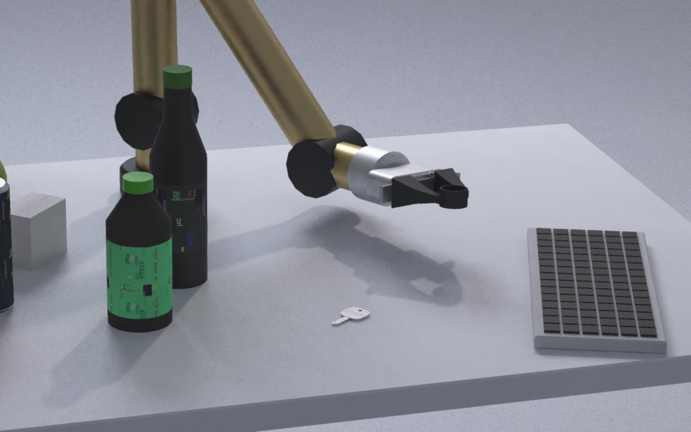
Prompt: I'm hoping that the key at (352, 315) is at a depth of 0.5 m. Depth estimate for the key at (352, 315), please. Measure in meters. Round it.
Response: 2.1 m

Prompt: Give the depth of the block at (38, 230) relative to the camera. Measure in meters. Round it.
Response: 2.2 m

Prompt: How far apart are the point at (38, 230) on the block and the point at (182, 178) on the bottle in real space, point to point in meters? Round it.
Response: 0.2 m

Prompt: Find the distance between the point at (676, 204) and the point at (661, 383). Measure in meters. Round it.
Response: 2.4 m

